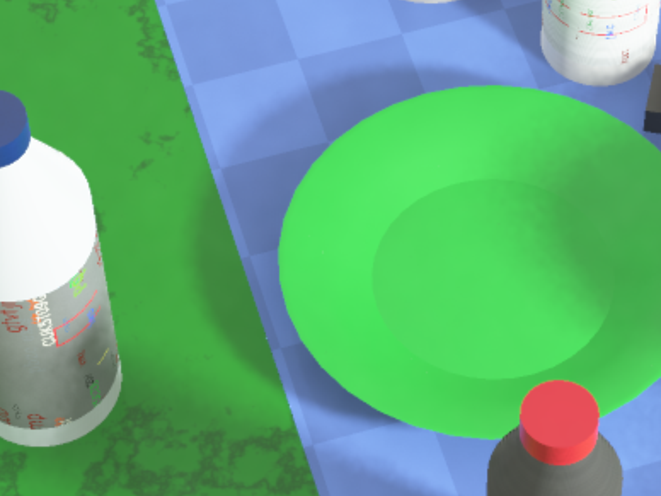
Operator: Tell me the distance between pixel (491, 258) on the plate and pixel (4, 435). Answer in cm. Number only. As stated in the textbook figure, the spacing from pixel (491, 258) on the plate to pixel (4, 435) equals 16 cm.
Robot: 16
